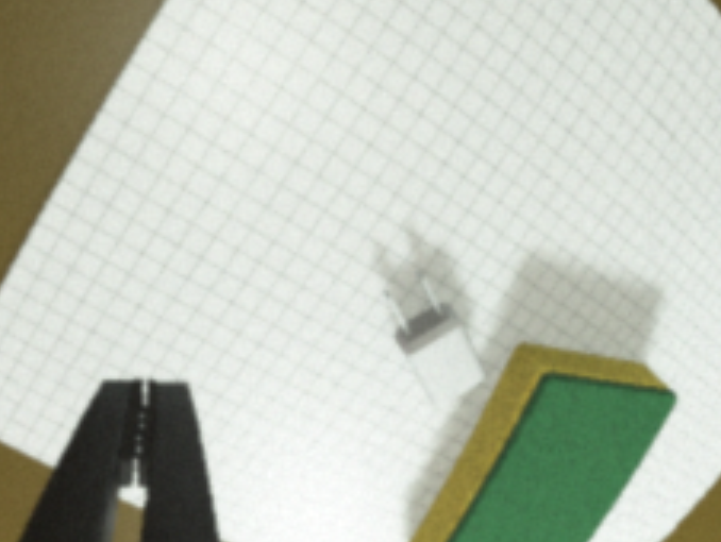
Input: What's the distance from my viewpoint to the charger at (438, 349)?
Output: 9 inches.
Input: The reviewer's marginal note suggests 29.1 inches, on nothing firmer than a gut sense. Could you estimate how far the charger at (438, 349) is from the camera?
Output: 9 inches.
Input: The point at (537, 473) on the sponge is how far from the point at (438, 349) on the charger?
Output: 2.9 inches.
